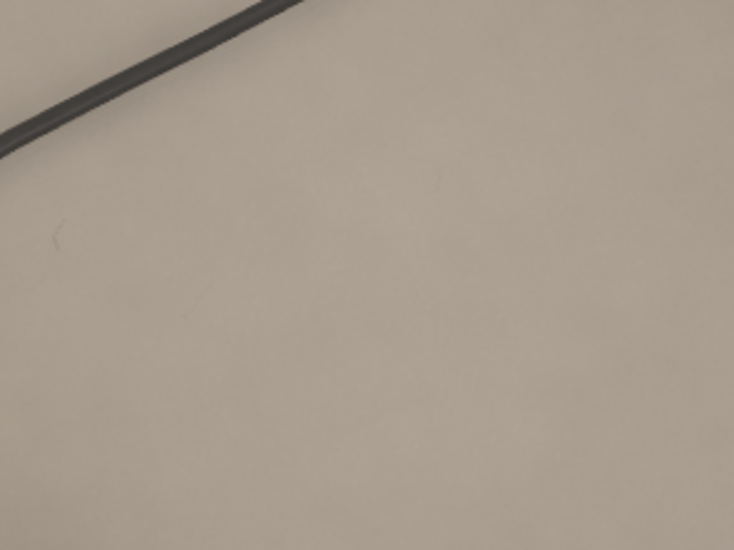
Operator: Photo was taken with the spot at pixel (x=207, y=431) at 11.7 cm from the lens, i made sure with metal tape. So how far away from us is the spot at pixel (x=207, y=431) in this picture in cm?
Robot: 11.7 centimetres
